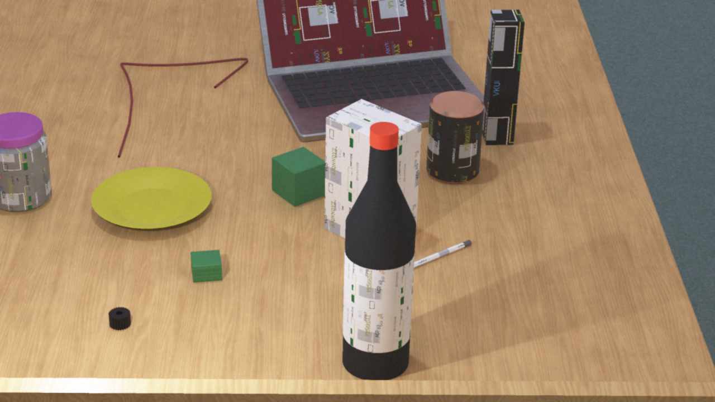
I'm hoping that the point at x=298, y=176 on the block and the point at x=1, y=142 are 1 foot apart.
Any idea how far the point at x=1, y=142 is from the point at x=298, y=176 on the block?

1.3 feet.

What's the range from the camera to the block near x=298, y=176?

6.3 feet.

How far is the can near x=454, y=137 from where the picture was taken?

6.4 feet.

